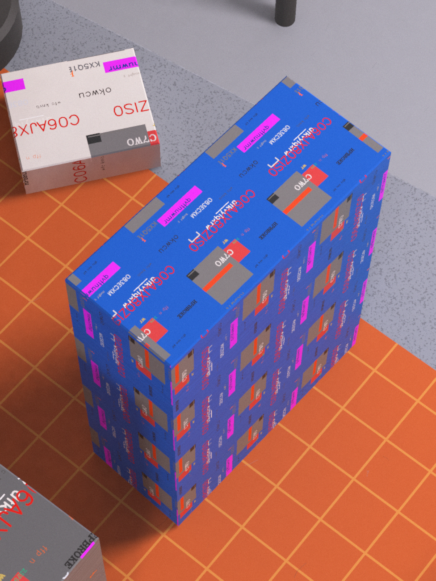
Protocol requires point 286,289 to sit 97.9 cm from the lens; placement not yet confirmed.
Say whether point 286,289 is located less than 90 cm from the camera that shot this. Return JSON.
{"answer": true}
